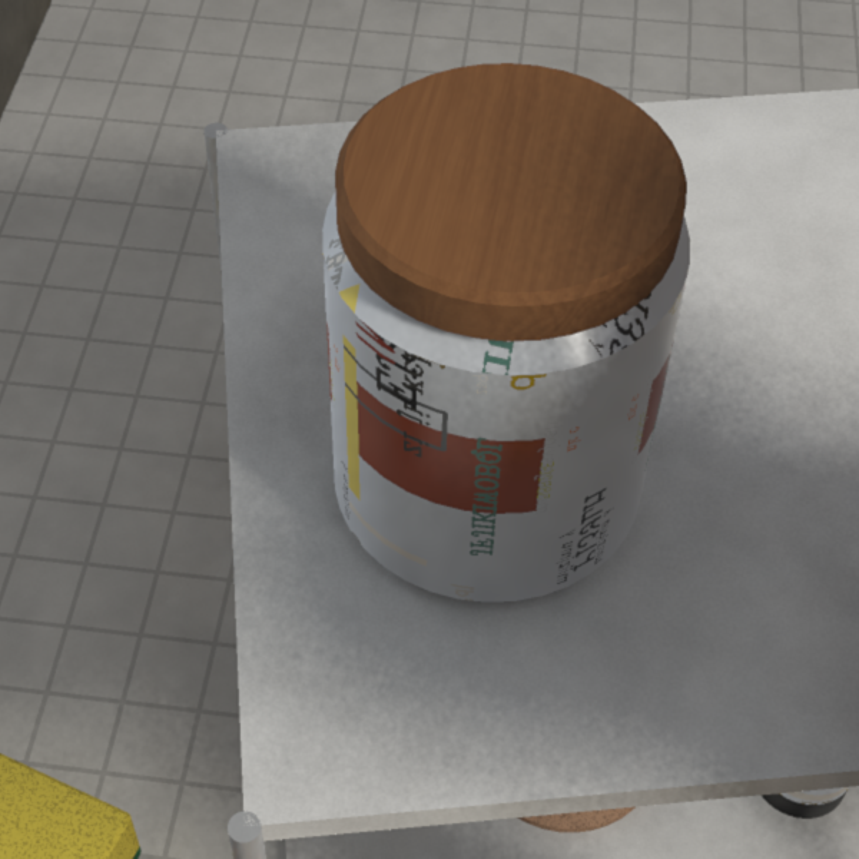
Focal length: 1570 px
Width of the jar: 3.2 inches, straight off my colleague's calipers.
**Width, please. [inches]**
3.2 inches

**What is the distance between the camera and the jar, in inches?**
13.1 inches

